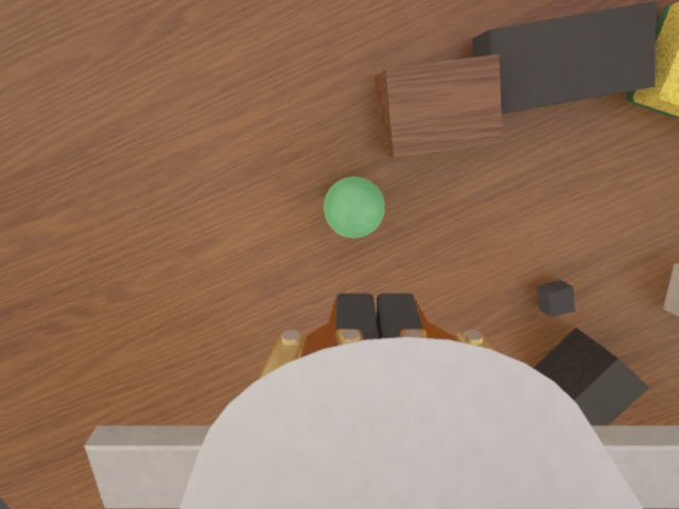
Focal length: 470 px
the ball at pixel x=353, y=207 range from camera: 28.5 cm
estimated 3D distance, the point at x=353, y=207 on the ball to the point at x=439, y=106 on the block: 7.7 cm
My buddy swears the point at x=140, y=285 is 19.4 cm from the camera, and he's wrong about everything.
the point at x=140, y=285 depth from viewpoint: 32.9 cm
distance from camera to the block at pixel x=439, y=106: 27.2 cm
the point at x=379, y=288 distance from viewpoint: 34.2 cm
